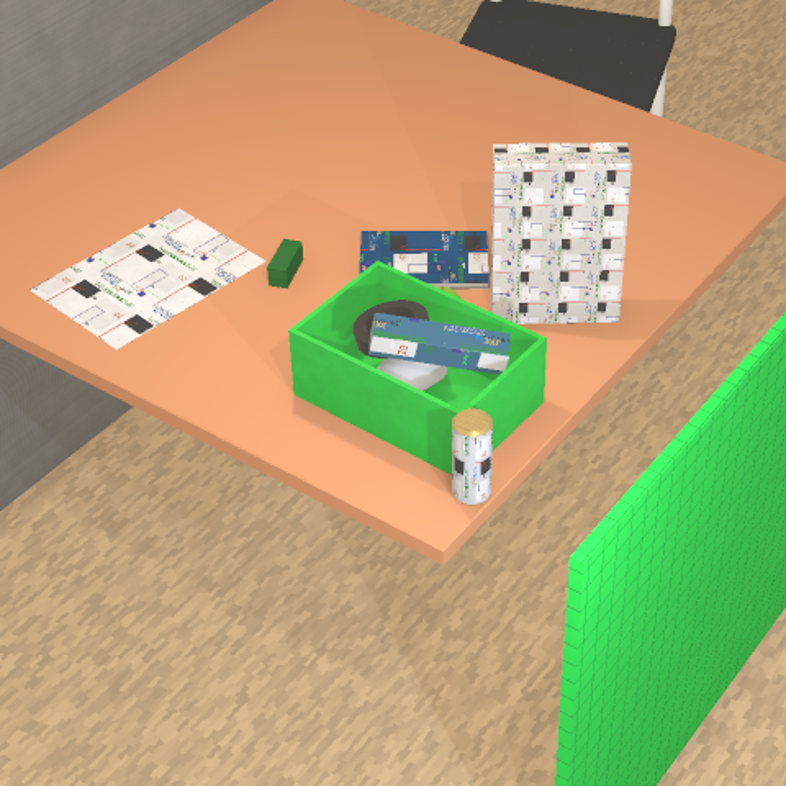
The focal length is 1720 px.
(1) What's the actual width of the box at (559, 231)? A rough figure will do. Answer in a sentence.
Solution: For the box at (559, 231), the width is 19 centimeters.
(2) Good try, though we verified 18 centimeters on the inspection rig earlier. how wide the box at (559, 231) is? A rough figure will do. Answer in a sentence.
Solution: In reality, the box at (559, 231) is 18 centimeters wide.
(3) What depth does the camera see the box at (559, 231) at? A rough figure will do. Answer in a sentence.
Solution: The box at (559, 231) sits 232 centimeters from the camera.
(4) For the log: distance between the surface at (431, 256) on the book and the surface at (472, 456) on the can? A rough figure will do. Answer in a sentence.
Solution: In the real scene, the surface at (431, 256) on the book and the surface at (472, 456) on the can are separated by 52 centimeters, point to point.
